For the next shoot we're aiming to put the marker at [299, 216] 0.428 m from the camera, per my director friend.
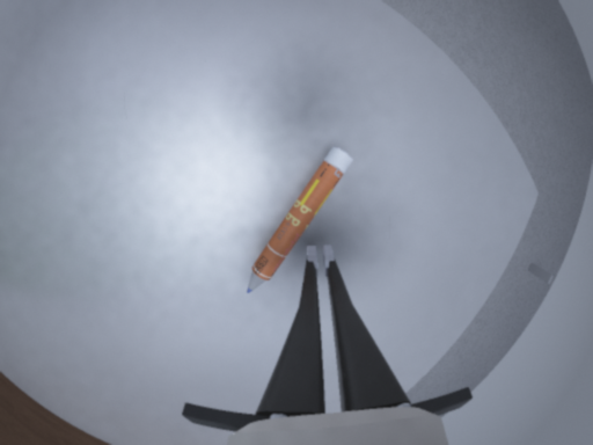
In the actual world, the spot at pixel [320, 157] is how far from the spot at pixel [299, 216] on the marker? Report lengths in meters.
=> 0.041
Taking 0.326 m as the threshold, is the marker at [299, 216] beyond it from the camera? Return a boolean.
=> false
